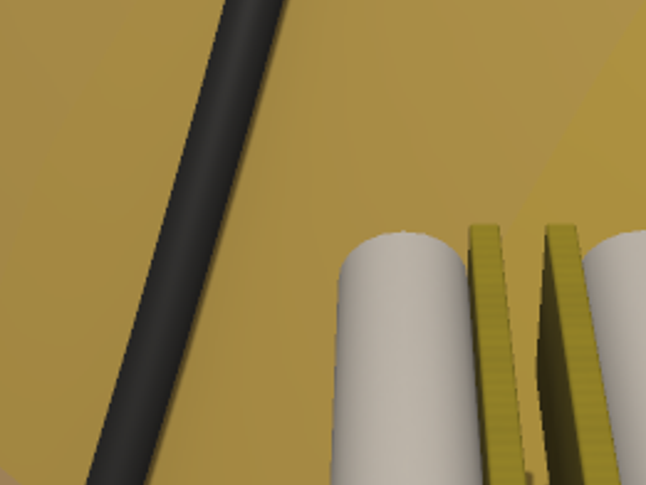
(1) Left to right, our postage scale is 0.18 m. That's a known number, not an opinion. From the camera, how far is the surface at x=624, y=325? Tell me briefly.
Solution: Somewhere near 0.101 m.
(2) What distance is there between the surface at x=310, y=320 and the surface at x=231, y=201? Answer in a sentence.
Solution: I get 0.017 m.
